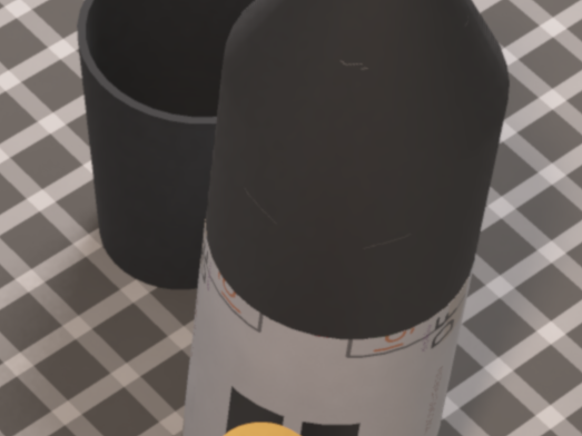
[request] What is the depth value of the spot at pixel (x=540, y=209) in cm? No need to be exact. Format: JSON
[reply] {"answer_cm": 128}
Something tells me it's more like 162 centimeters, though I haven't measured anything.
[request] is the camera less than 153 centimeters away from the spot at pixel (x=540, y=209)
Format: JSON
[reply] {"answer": true}
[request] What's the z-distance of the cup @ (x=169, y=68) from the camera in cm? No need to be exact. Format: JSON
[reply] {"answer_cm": 124}
